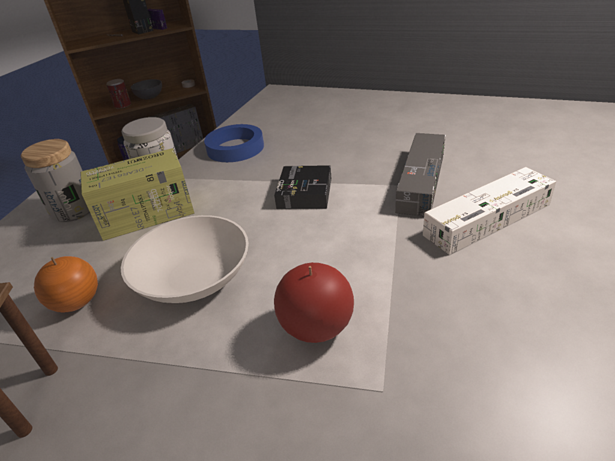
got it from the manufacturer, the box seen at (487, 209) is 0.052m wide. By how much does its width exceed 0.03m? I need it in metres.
0.022m

